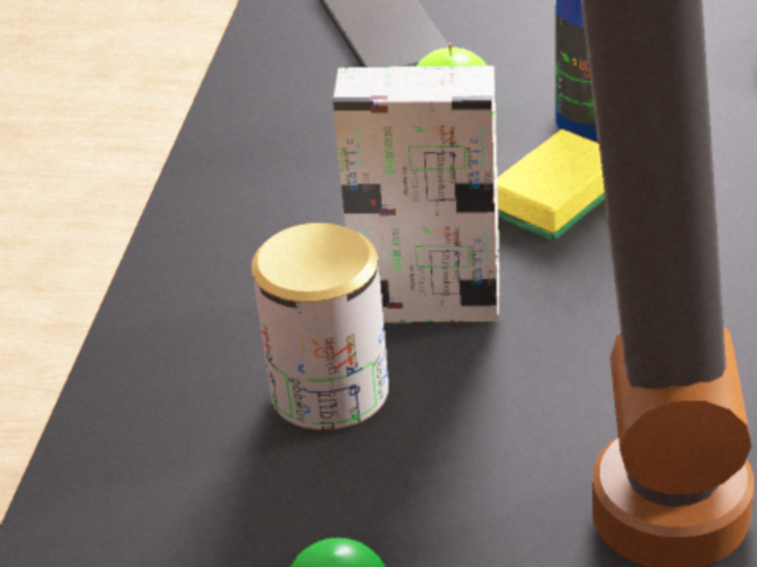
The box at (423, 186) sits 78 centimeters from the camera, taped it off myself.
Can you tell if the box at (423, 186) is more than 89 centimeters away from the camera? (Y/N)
N.

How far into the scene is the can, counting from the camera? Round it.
73 centimeters.

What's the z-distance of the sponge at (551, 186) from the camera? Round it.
89 centimeters.

